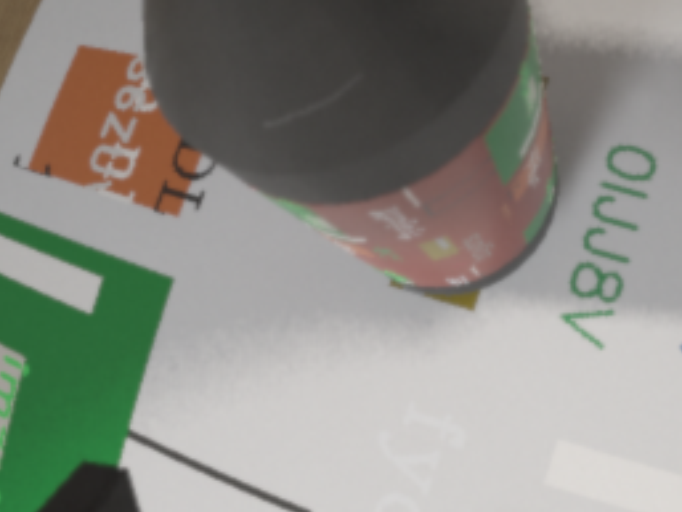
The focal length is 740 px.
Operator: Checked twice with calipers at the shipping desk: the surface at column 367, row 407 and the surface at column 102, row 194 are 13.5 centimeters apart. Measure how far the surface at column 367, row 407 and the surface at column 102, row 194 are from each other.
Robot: 13.5 centimeters
